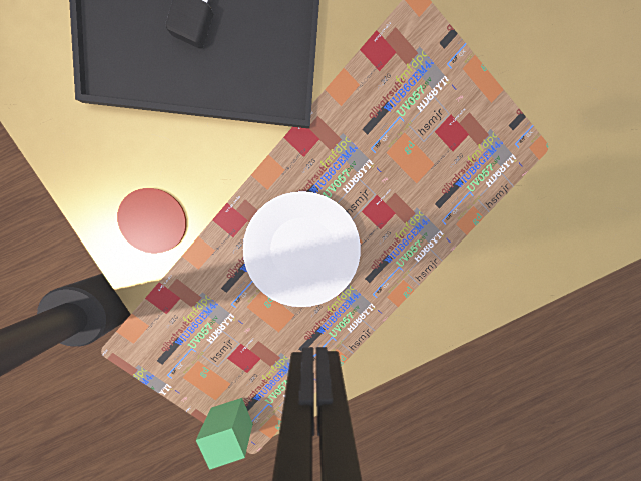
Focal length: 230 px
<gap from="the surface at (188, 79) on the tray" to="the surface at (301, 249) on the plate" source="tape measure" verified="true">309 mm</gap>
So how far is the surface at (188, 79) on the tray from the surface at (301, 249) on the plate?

It comes to 309 mm.

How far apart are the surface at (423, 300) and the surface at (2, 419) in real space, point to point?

Straight line: 2132 mm.

